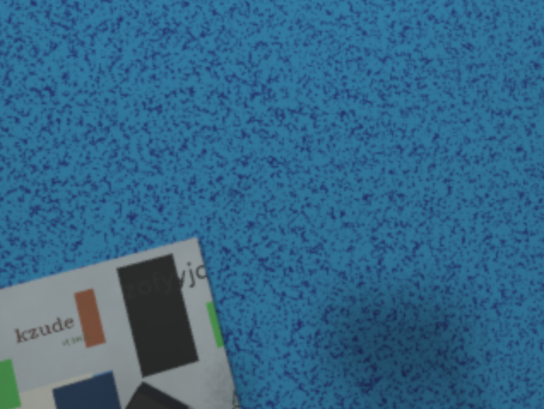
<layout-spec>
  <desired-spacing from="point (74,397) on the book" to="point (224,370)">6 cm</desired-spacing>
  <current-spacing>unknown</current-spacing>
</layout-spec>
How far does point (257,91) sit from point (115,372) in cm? 17.1
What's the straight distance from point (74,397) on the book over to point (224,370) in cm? 7.6
